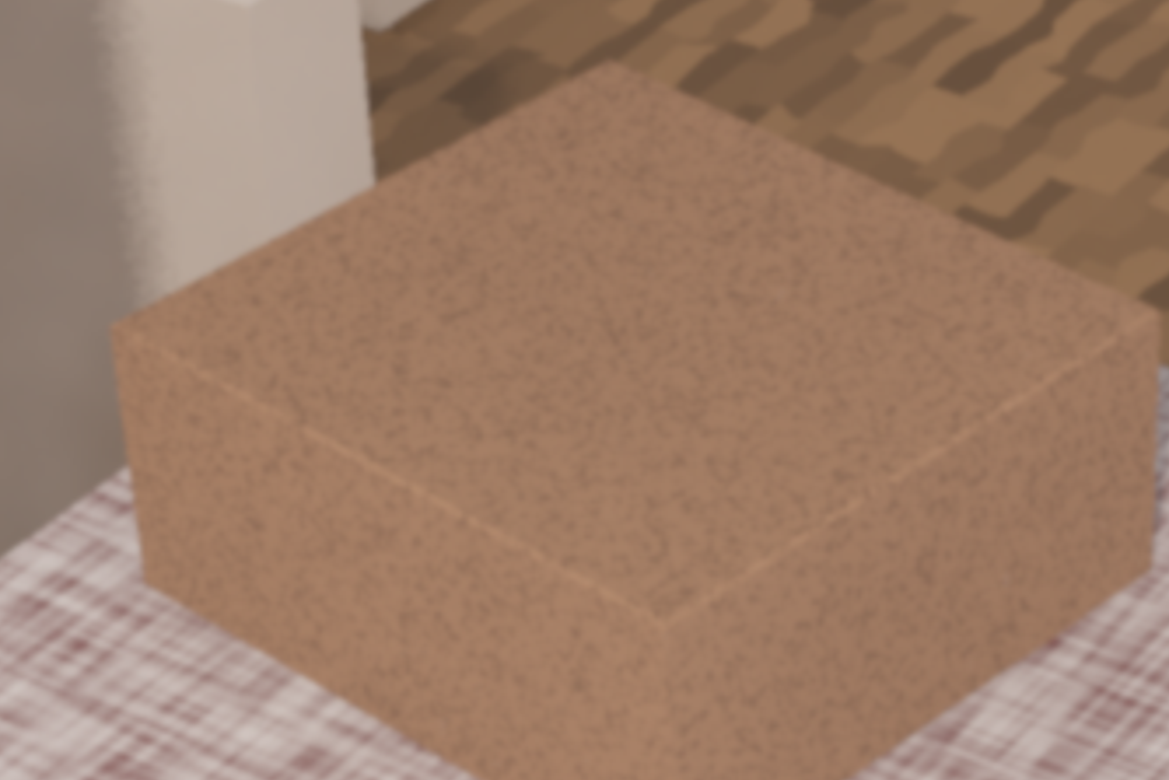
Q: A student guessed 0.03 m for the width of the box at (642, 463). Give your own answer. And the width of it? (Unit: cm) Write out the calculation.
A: Distance from the camera ~ 79.9 cm
Opposite edges: (286, 234), (1017, 662)
Size in the image = sqrt((1017 - 286)**2 + (662 - 234)**2) = 847 px
Focal length ~ 4590 px
True size = distance from the camera * size in the image / focal length = 79.9 * 847 / 4590 = 14.7 cm
